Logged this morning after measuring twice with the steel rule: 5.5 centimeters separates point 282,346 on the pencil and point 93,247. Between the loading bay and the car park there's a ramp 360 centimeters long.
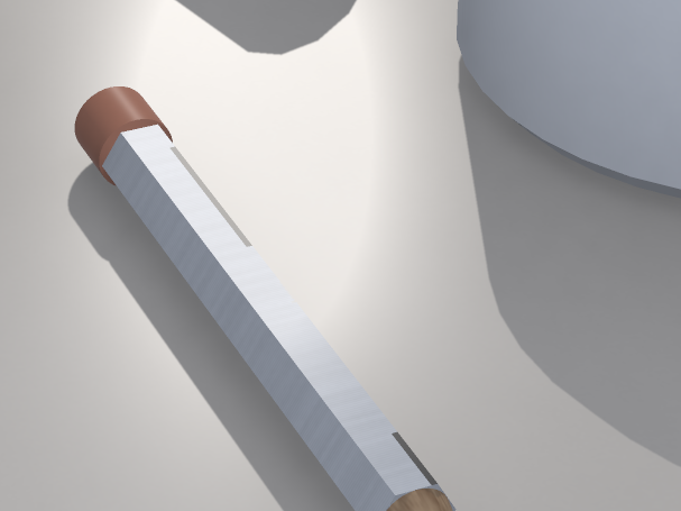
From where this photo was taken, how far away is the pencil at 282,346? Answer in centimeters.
about 43.5 centimeters

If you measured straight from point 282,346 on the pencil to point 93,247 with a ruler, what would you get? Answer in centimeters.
5.5 centimeters

